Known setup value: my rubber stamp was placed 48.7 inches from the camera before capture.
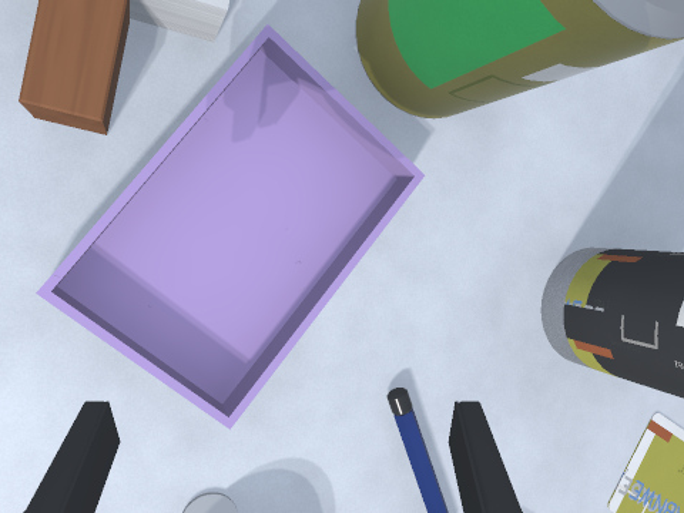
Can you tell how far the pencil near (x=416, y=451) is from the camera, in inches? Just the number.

9.8

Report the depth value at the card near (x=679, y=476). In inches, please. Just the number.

12.2

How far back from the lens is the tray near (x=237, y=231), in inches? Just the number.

8.8

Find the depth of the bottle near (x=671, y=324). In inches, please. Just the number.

8.3

